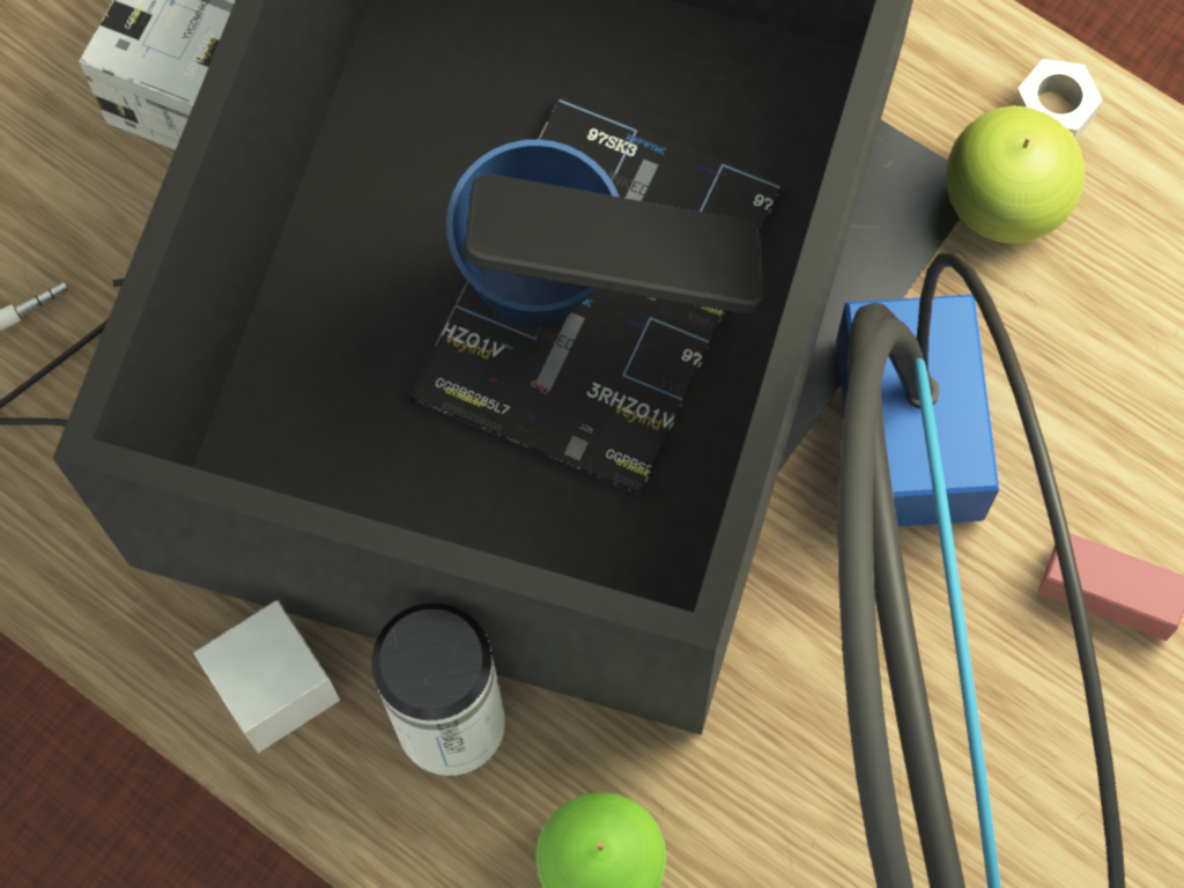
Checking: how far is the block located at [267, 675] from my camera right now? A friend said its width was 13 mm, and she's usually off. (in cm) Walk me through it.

Actual span ≈ 4.6 cm
Edges: (225, 702), (308, 650)
Apparent span = √((308 - 225)² + (702 - 650)²) = 98 px
Focal length ≈ 2320 px
Distance = focal length × actual span / apparent span = 2320 × 4.6 / 98 = 108.9 cm
